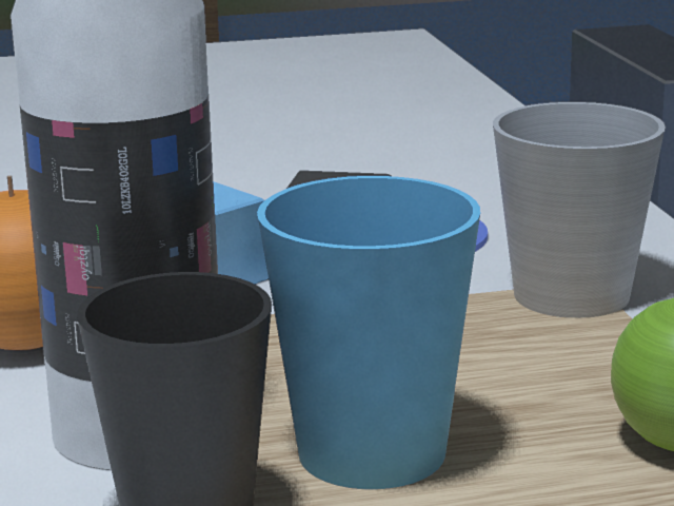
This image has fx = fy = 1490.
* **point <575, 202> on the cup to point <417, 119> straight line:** 40.3 cm
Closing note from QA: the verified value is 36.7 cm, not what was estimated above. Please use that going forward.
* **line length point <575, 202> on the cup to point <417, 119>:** 36.7 cm
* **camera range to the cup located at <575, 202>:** 66.6 cm
